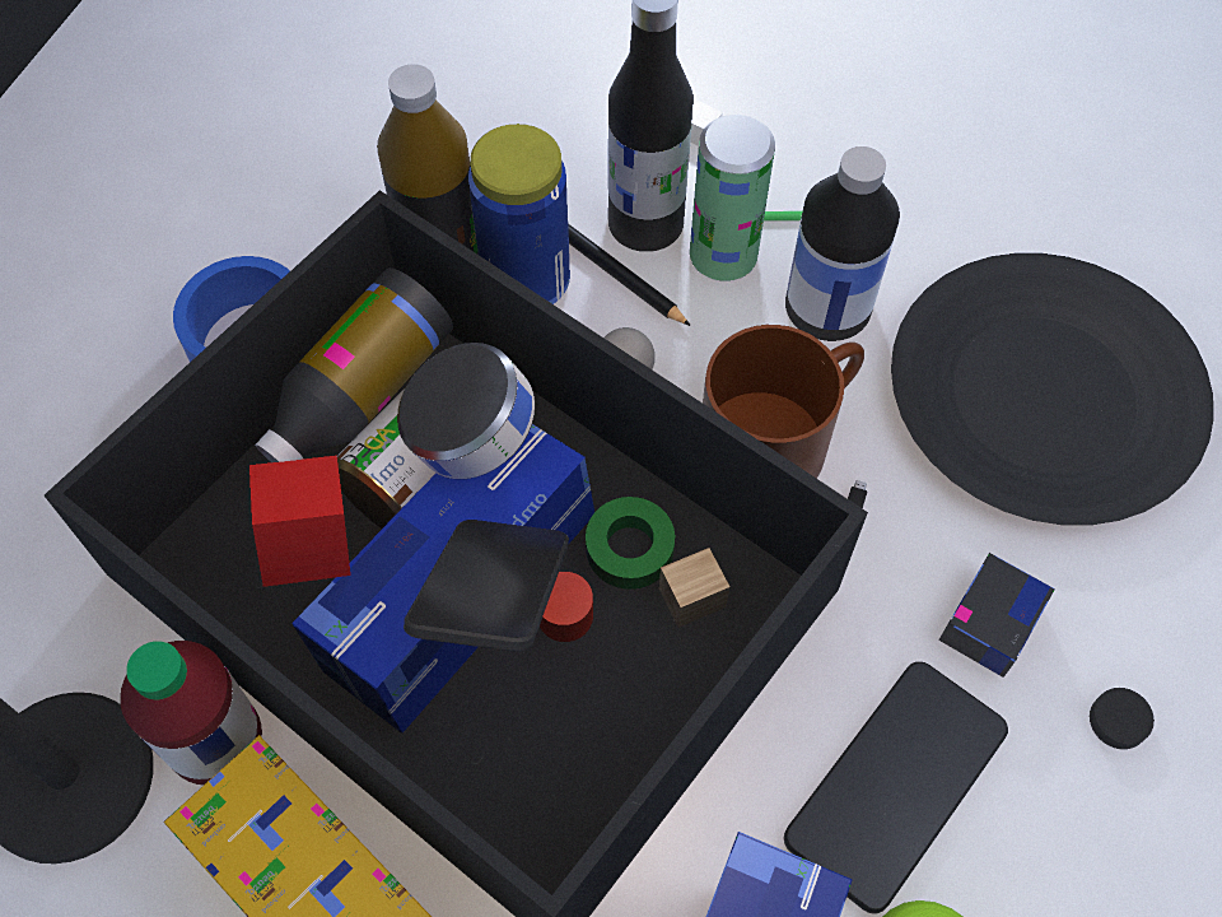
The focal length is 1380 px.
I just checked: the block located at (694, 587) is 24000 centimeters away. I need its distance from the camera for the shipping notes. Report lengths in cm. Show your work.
24000 centimeters can't be right, so I'll go by the picture.
True size ≈ 4.1 cm
Endpoints: (665, 599), (722, 575)
Size in pixels = sqrt((722 - 665)^2 + (599 - 575)^2) = 62 px
Distance from the camera = focal length * true size / size in pixels = 1380 * 4.1 / 62 = 91.3 cm
